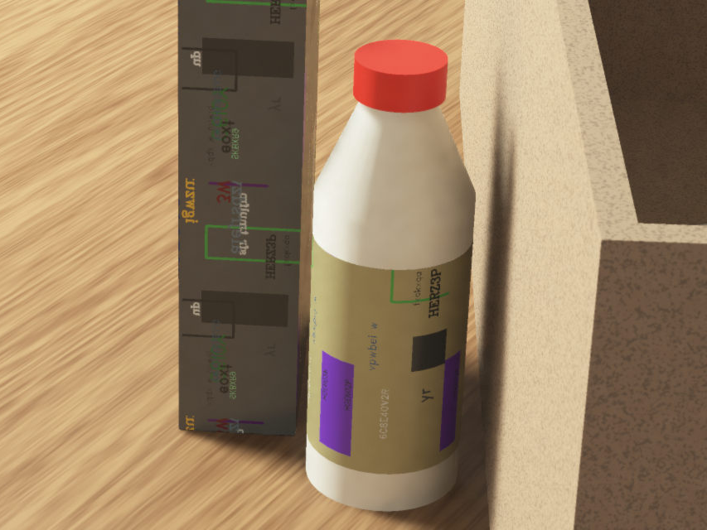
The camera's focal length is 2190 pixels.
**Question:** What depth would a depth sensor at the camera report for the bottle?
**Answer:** 70.8 cm

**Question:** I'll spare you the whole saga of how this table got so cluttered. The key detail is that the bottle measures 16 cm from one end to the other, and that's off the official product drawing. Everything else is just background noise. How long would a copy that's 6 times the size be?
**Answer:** 96 cm

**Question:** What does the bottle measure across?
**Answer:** 5.2 cm

